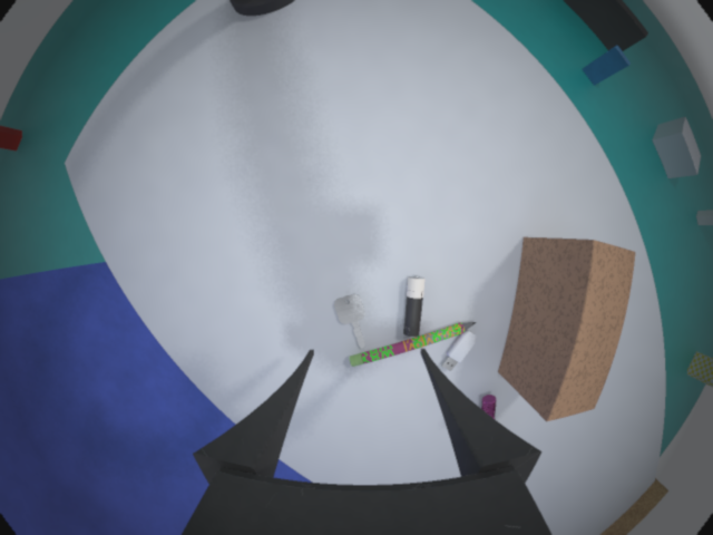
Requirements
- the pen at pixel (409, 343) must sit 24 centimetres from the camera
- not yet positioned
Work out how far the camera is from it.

~22.4 centimetres.

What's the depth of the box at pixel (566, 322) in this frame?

~15.2 centimetres.

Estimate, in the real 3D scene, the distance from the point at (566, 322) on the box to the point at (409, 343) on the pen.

~13.2 centimetres.

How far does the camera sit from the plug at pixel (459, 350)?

~22.6 centimetres.

